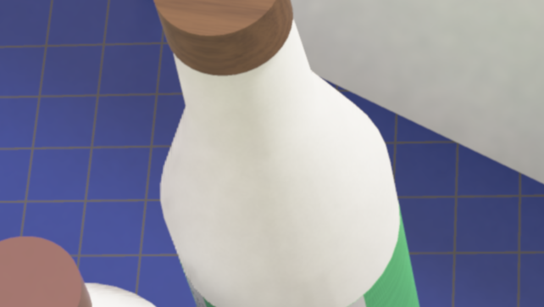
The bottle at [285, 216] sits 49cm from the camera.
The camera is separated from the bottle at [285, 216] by 49cm.
